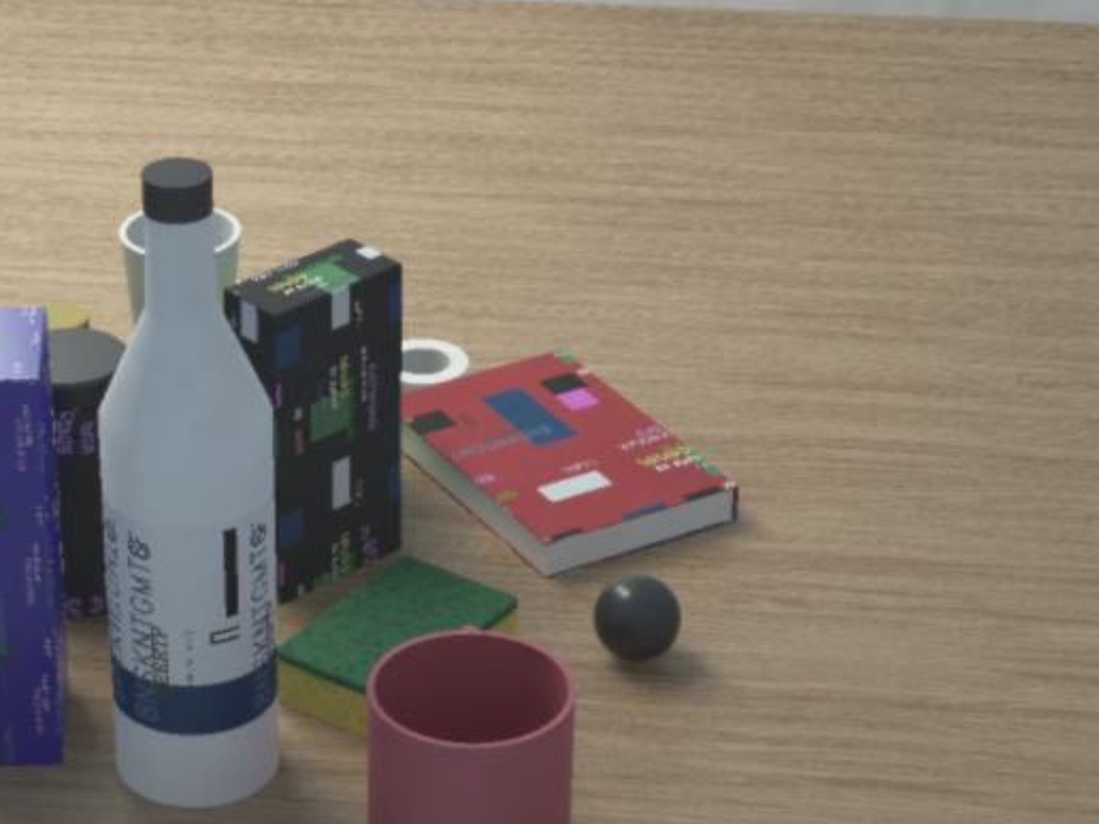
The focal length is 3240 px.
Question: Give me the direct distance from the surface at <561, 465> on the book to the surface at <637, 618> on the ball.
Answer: 0.17m.

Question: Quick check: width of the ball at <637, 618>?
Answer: 0.04m.

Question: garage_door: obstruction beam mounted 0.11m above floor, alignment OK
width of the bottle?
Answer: 0.07m.

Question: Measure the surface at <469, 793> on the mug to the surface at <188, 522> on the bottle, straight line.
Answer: 0.17m.

